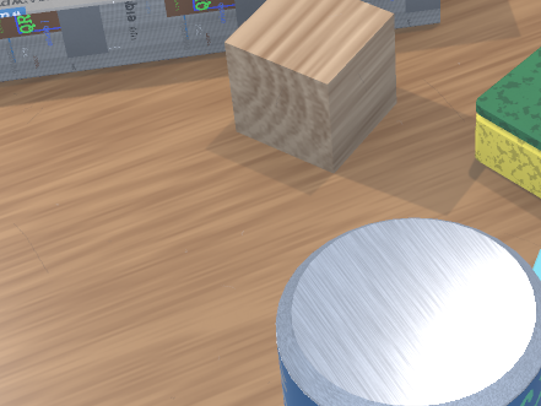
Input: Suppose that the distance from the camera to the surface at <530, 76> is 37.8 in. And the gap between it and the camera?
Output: 37.8 in
